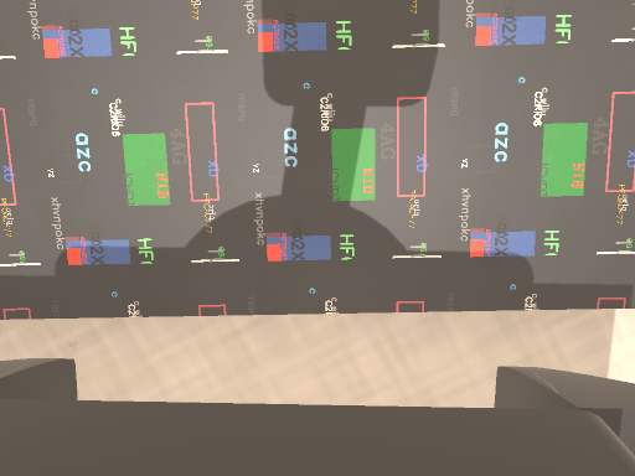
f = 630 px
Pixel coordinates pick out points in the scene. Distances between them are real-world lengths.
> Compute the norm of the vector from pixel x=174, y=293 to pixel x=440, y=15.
I get 95 mm.
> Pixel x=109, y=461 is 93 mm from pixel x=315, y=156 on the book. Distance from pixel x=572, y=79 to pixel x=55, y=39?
Straight line: 123 mm.
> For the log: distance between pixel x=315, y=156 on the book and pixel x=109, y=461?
According to the information above, 93 mm.
